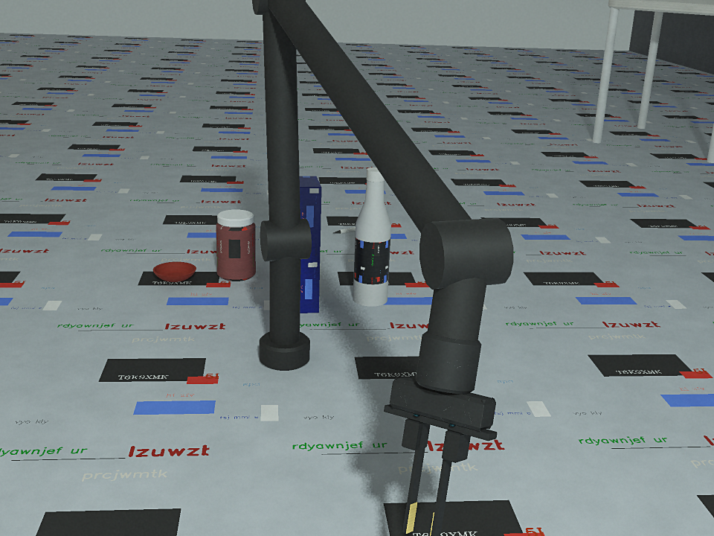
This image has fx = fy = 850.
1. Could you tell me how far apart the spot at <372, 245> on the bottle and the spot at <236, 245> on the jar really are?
approx. 25.7 cm
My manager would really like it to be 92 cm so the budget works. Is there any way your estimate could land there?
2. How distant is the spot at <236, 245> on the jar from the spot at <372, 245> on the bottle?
approx. 25.7 cm
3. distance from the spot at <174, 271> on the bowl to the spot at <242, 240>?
approx. 15.1 cm
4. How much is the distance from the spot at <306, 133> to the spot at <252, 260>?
approx. 134.1 cm
